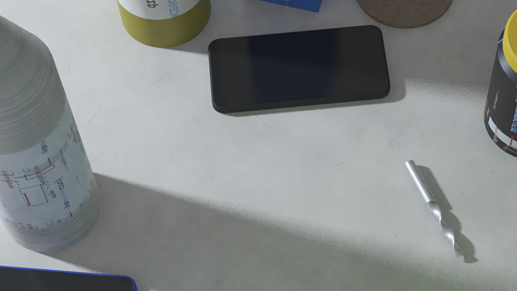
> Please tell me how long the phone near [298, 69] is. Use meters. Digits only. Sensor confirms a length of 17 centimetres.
0.17
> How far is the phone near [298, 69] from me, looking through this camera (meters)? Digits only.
1.197
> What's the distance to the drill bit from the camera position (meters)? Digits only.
1.125
